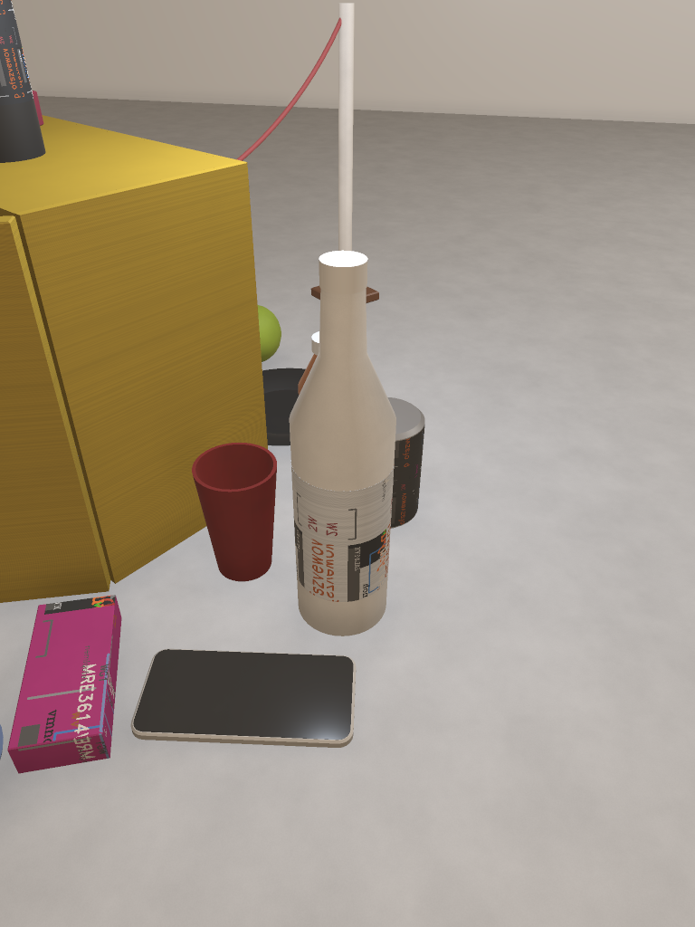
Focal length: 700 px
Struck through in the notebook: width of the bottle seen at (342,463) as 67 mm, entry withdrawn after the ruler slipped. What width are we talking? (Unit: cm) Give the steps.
Distance from the camera ≈ 49.0 cm
Edges: (290, 443), (395, 443)
Apparent span = 395 − 290 = 105 px
Actual span = distance from the camera × apparent span / focal length = 49.0 × 105 / 700 = 7.3 cm
